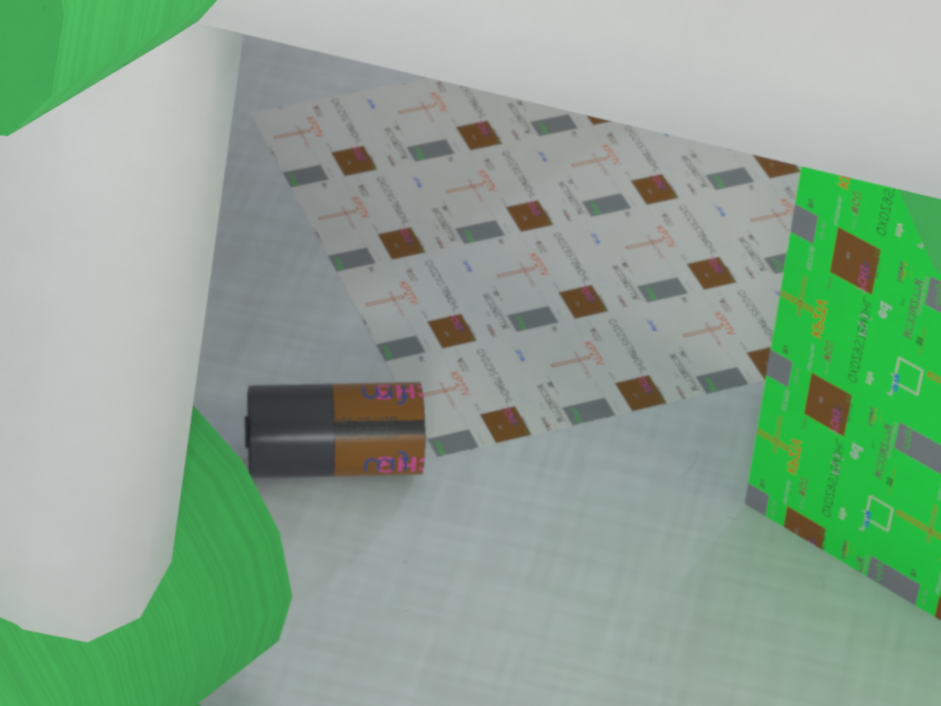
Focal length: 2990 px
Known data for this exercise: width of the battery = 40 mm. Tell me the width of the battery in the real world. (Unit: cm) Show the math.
Actual size ≈ 4.0 cm (from the question)
There's nothing to calculate: the width is 4.0 cm.
